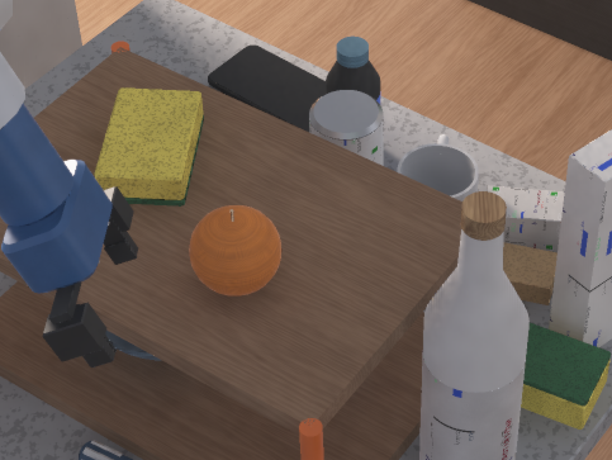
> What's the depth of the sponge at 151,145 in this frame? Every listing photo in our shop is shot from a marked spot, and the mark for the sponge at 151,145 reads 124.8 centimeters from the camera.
124.8 centimeters
